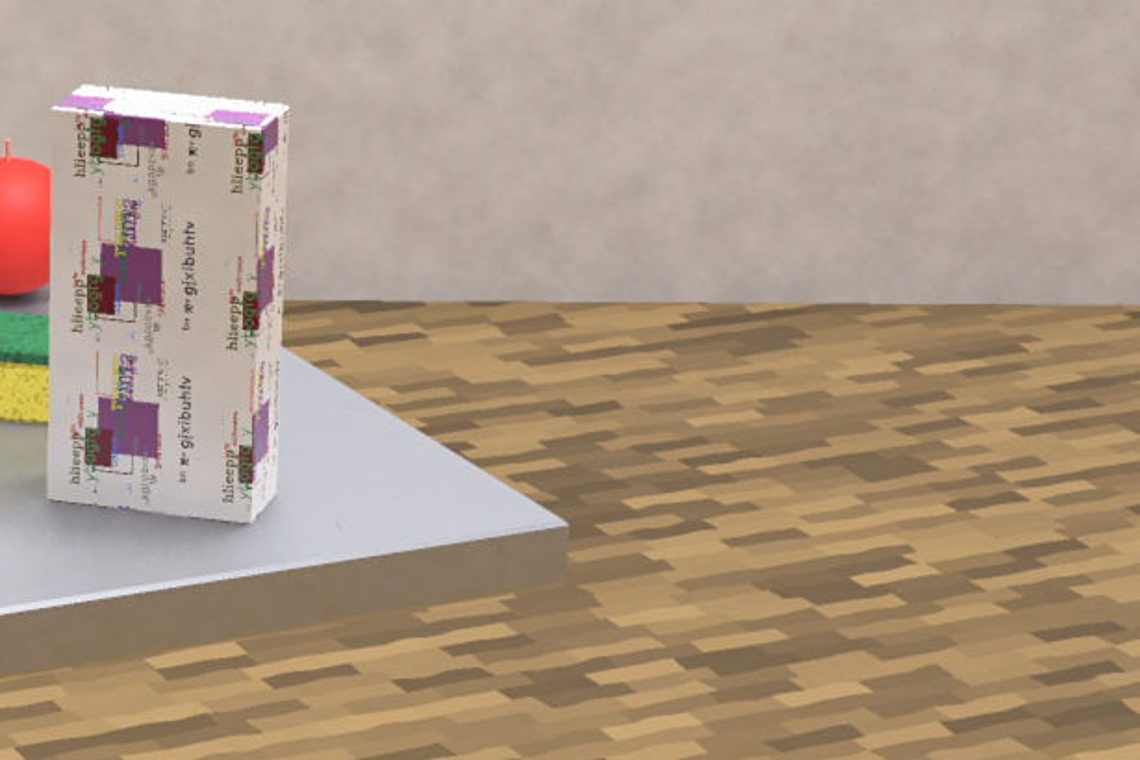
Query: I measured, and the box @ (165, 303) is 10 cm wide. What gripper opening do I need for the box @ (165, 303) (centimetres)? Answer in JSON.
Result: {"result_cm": 10}
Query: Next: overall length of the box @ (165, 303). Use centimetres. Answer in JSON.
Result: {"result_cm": 18}
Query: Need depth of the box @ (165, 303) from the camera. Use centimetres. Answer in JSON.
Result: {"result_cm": 169}
